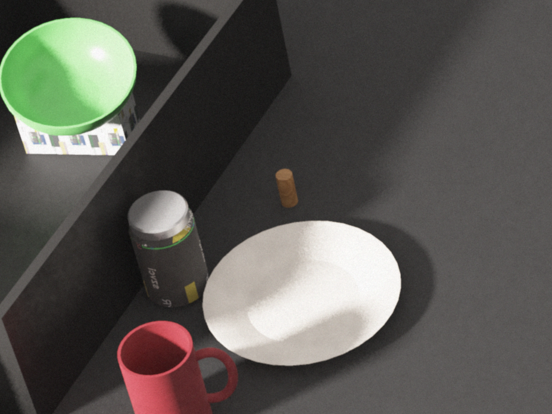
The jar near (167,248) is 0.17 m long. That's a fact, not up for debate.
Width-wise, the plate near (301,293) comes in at 0.28 m.
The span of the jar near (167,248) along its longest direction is 0.17 m.
